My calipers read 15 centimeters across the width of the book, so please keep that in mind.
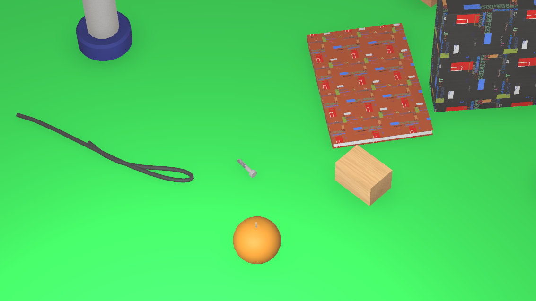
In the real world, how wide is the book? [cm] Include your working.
Real span = 15.0 cm (your figure)
So the width is 15.0 cm.
